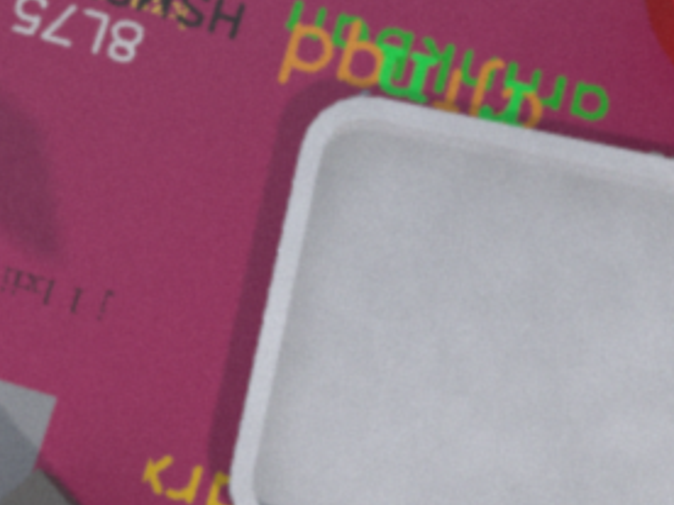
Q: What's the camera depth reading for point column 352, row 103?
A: 350 mm
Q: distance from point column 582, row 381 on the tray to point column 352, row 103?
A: 116 mm
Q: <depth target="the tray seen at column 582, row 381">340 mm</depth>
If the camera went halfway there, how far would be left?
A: 170 mm
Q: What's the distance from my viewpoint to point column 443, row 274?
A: 344 mm
